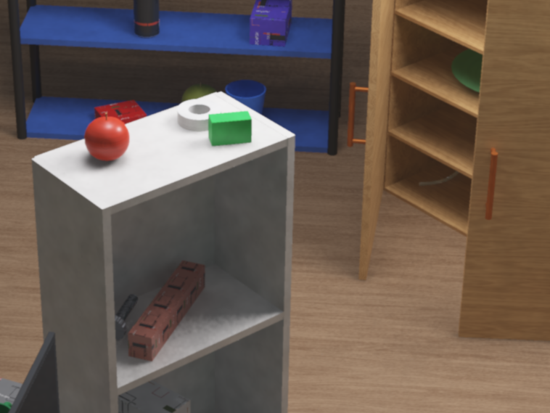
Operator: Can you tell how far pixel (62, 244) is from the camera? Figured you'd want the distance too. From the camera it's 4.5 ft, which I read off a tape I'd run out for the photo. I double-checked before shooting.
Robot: That's given as 4.5 ft.
